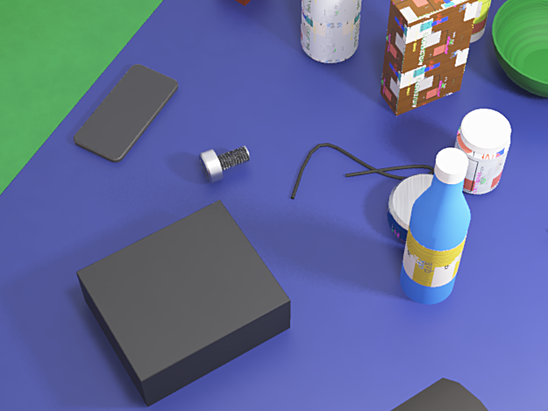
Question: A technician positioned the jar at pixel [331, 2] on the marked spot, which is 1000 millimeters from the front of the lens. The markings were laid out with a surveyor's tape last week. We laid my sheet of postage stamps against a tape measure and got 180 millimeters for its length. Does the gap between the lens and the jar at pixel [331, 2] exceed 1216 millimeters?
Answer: no

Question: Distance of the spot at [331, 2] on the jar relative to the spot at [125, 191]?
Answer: It comes to 251 millimeters.

